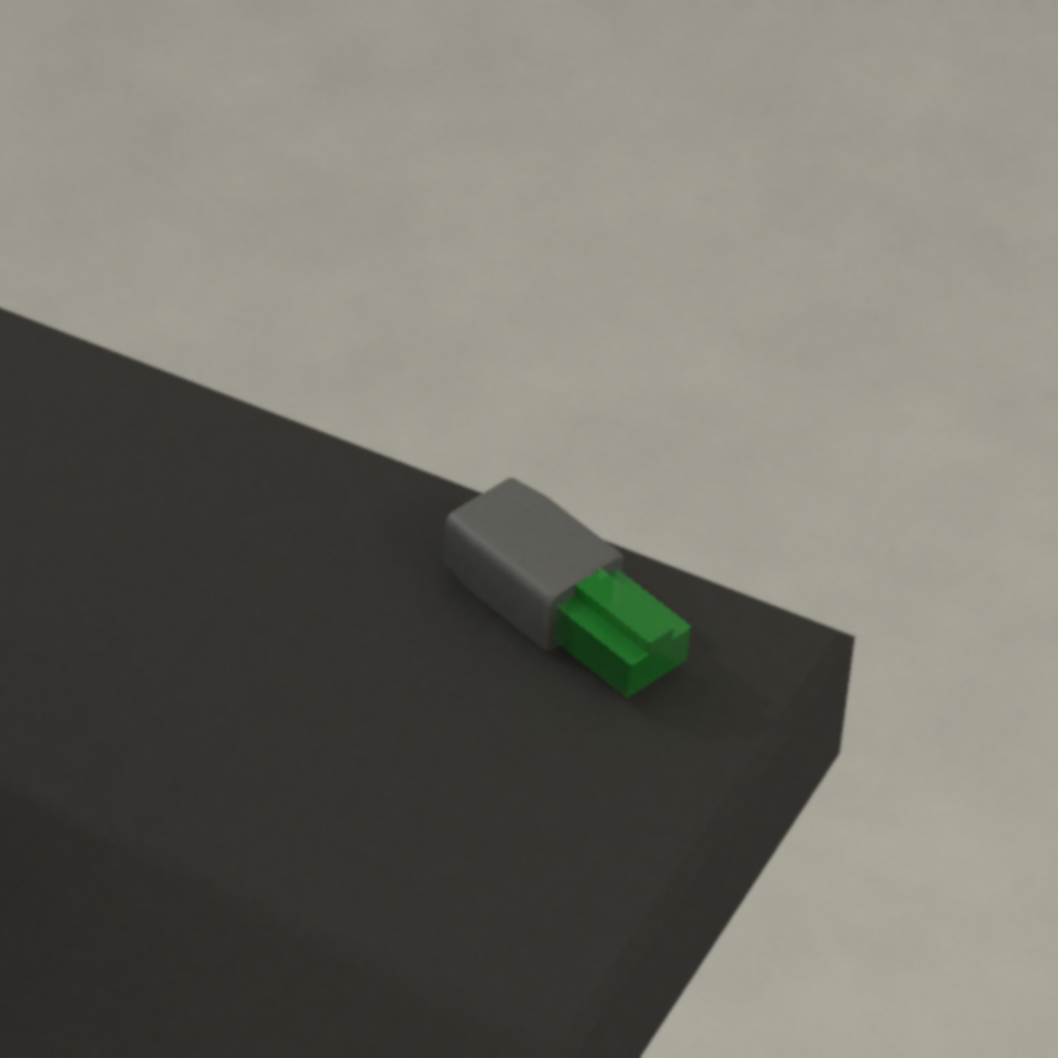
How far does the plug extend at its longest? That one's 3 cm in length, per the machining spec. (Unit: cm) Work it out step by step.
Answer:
Physical span ≈ 3.0 cm (given)
There's nothing to calculate: the length is 3.0 cm.
